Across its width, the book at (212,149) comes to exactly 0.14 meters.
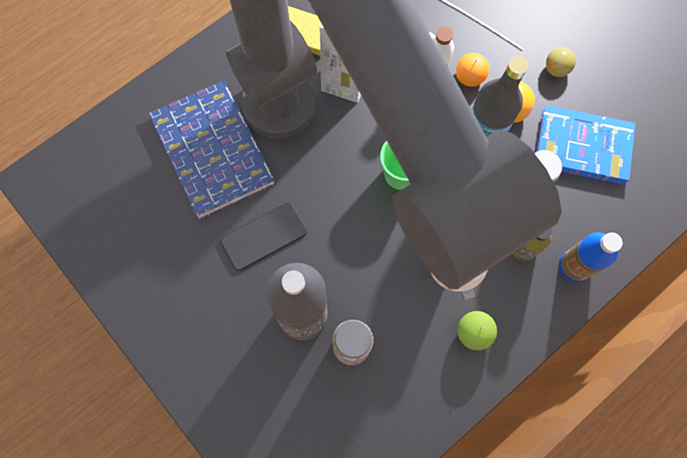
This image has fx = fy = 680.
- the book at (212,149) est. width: 0.14 meters
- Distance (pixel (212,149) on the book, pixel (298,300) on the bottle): 0.4 meters
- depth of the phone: 1.1 meters
